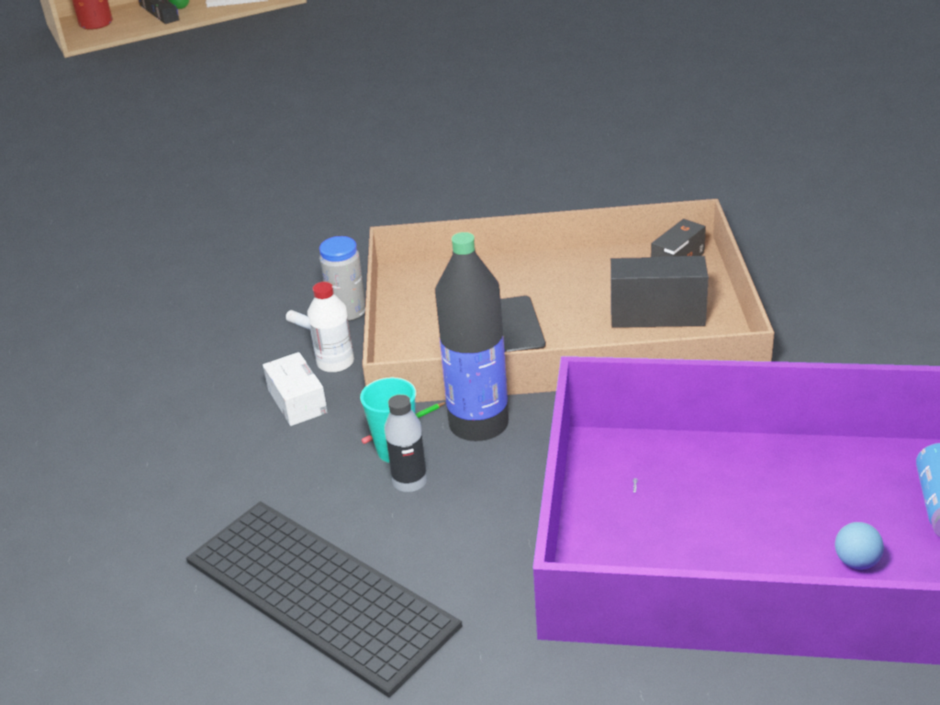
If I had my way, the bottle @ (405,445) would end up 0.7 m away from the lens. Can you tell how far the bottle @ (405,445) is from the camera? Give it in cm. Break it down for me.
True size ~ 4.8 cm
Edge pixels: (386, 445), (422, 440)
Size in pixels = sqrt((422 - 386)**2 + (445 - 440)**2) = 36 px
Focal length ~ 1210 px
Depth = focal length * true size / size in pixels = 1210 * 4.8 / 36 = 161.3 cm
